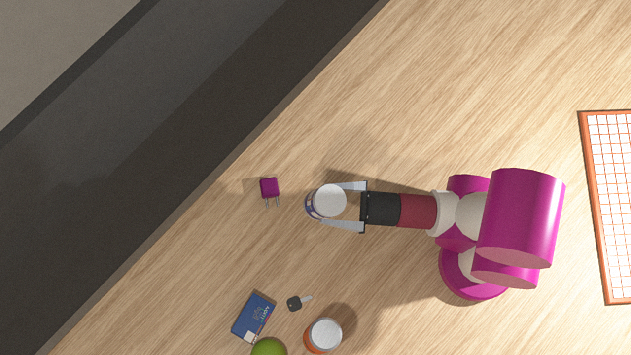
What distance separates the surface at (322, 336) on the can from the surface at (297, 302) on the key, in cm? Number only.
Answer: 15
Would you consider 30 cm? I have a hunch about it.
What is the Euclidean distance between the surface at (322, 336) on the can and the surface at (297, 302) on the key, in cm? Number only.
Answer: 15
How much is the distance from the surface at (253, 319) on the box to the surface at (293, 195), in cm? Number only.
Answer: 24
